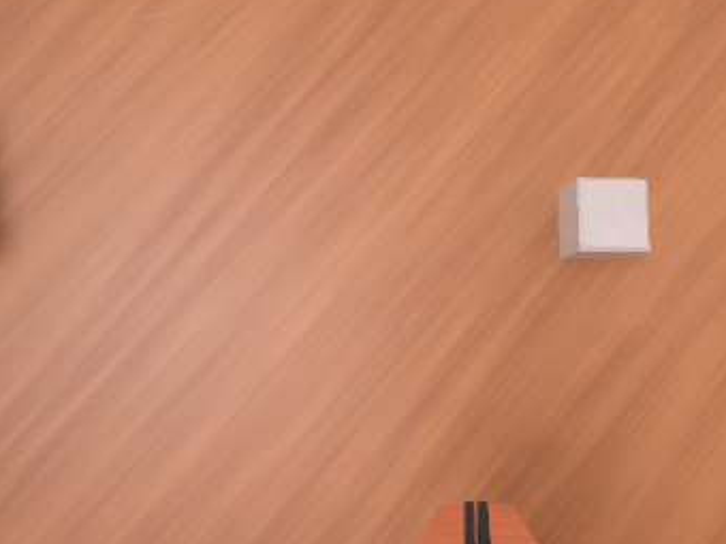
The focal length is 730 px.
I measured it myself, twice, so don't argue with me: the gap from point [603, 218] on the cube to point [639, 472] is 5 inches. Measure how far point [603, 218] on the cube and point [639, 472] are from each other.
5 inches
